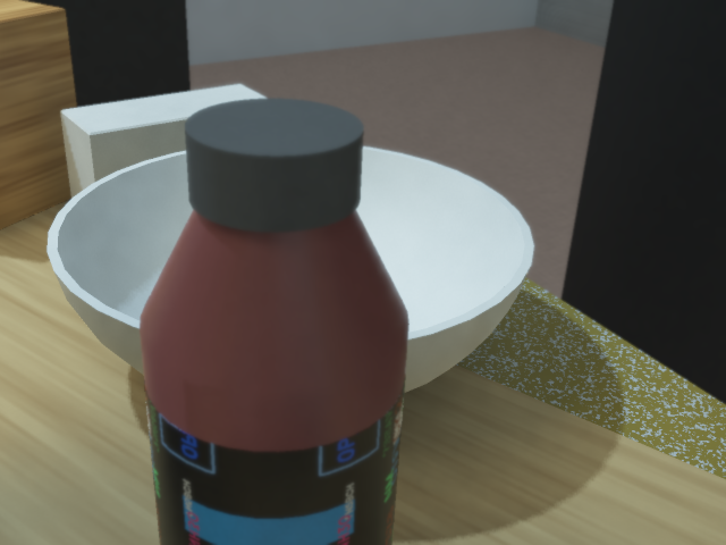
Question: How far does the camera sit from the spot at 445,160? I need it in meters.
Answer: The camera is 2.285 m from the spot at 445,160.

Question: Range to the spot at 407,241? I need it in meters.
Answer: 0.337 m from the camera.

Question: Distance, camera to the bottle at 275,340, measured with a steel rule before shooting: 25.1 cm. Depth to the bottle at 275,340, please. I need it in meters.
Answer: Depth: 0.251 m.

